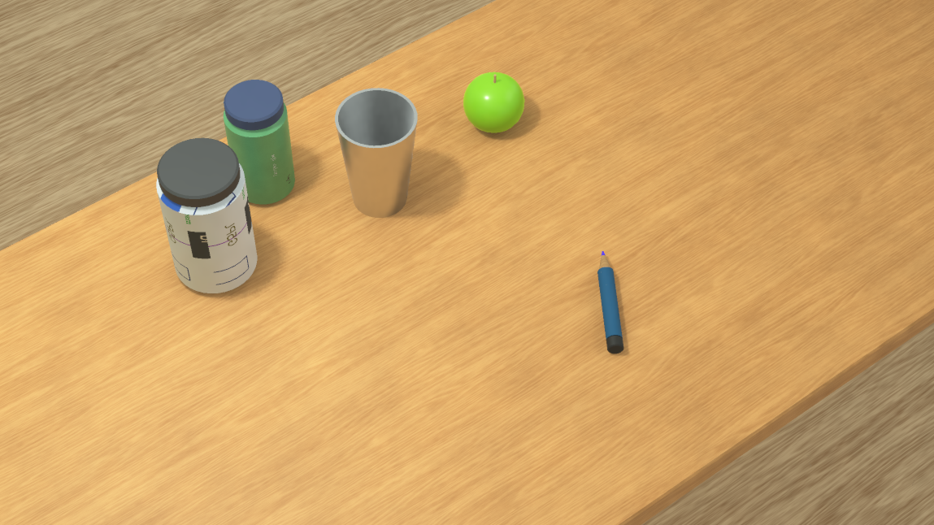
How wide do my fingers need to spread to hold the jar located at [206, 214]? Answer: Somewhere near 0.08 m.
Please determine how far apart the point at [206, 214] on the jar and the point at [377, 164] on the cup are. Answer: Approximately 0.18 m.
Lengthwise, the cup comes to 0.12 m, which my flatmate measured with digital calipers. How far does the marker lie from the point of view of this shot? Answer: That's 1.31 m.
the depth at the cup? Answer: It's 1.32 m away.
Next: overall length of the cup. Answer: It's 0.12 m long.
